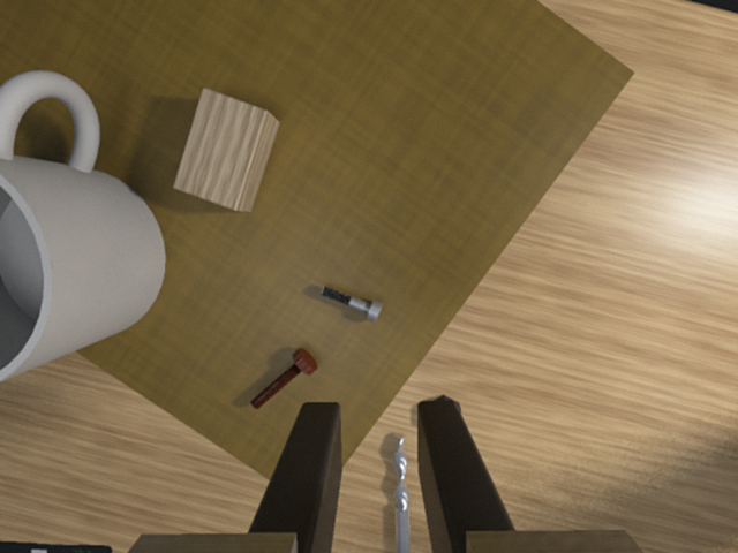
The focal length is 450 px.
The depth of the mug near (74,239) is 17 centimetres.
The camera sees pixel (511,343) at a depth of 23.7 centimetres.
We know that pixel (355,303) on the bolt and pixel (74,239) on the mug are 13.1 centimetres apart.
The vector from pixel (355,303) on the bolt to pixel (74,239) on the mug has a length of 13.1 centimetres.
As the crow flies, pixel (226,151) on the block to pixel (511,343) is 18.2 centimetres.
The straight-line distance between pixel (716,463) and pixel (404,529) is 18.2 centimetres.
